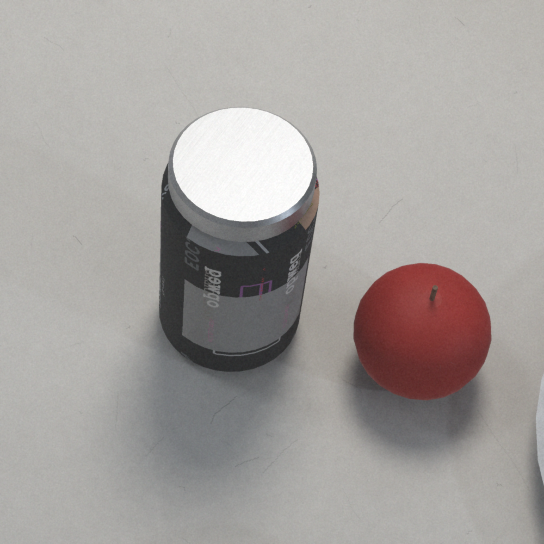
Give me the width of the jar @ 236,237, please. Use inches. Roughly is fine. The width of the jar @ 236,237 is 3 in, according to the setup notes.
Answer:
The answer is 3 in.
